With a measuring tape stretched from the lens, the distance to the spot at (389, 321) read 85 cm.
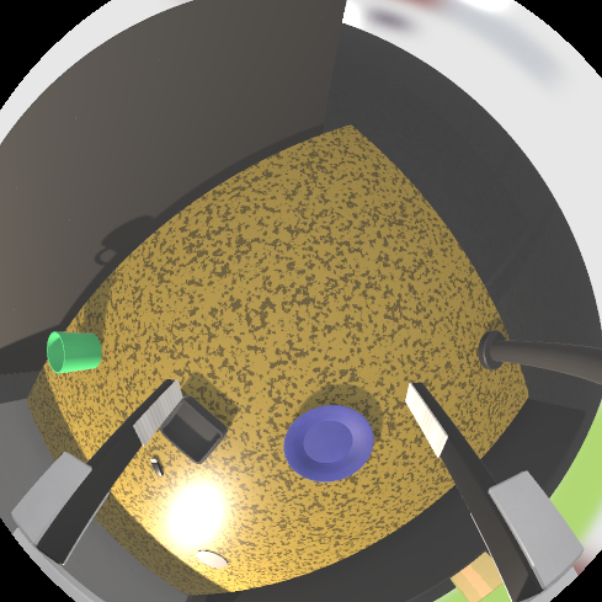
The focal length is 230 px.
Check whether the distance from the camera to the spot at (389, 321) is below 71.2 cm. no
